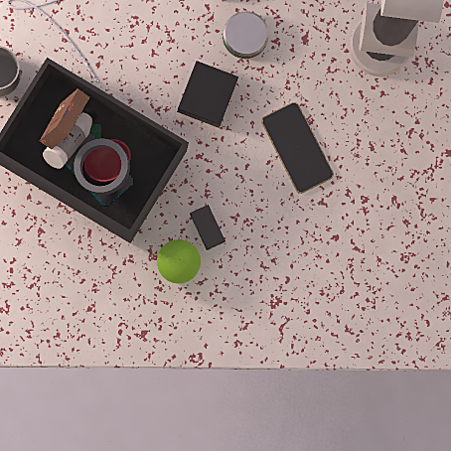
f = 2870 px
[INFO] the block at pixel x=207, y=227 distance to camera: 5.27 m.
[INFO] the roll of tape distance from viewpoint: 5.19 m.
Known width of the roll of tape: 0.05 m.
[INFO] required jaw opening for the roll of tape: 0.05 m.
